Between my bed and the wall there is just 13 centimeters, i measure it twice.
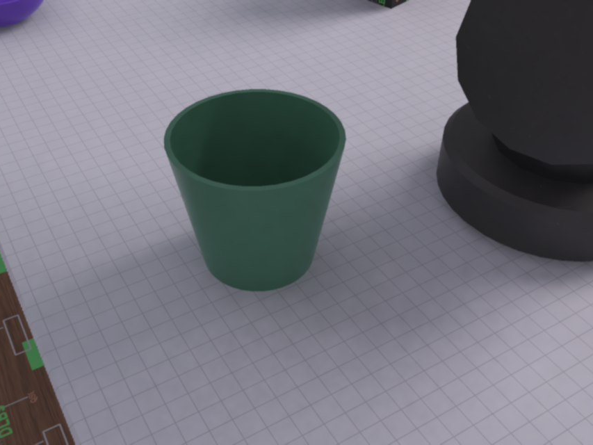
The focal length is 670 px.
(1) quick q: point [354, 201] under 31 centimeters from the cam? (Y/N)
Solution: N
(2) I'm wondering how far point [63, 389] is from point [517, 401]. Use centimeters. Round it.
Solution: 21 centimeters
